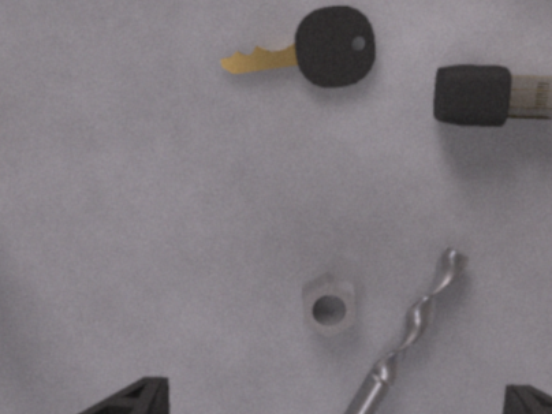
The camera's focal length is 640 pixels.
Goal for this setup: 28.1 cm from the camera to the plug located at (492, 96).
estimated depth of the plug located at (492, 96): 17.1 cm
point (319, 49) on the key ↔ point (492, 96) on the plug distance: 5 cm
